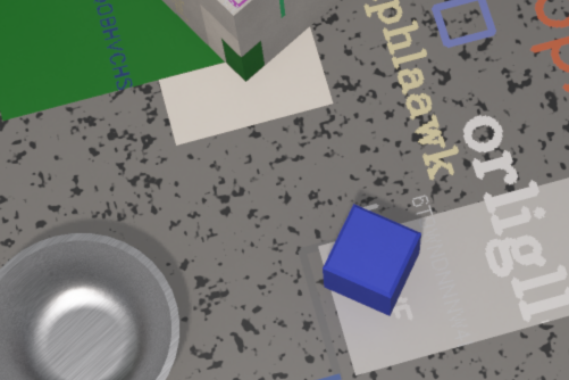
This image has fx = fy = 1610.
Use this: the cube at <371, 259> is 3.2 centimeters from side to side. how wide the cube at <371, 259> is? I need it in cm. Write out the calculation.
Real span = 3.2 cm (from the question)
No estimate is needed, so the answer is 3.2 cm.
